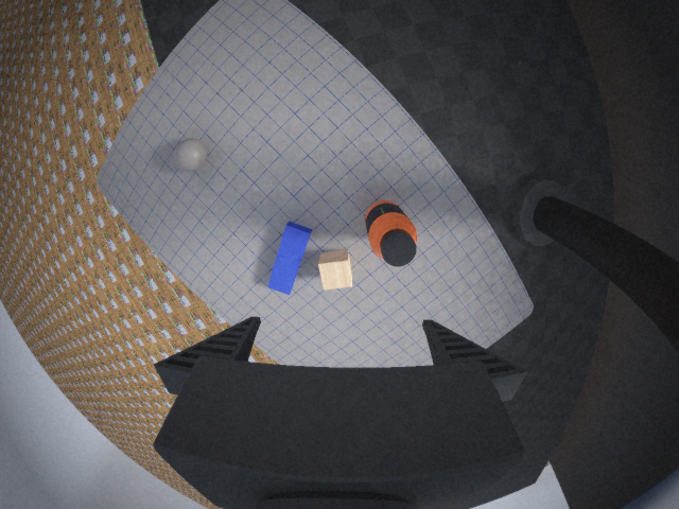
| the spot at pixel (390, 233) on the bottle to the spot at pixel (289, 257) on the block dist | 140 mm. |
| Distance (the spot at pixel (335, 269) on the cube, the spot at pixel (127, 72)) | 1420 mm. |
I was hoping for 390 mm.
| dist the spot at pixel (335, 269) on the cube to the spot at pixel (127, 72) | 1420 mm. |
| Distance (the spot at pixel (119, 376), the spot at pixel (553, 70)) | 2837 mm. |
